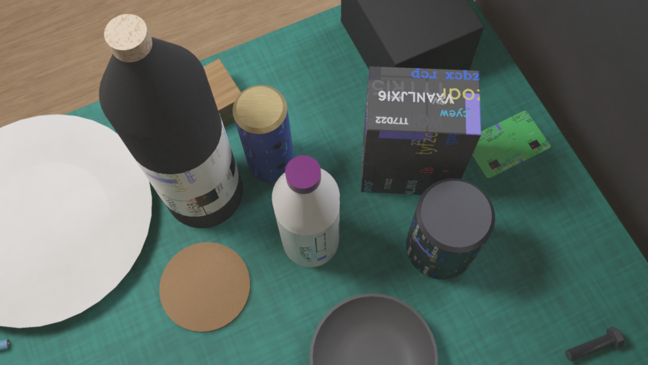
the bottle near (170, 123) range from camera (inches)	21.1
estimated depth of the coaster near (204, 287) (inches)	28.5
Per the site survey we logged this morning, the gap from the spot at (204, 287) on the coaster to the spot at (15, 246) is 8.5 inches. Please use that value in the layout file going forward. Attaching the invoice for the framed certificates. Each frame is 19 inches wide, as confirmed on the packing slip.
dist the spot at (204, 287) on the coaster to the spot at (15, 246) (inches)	8.5
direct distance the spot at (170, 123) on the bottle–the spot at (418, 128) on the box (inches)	8.8
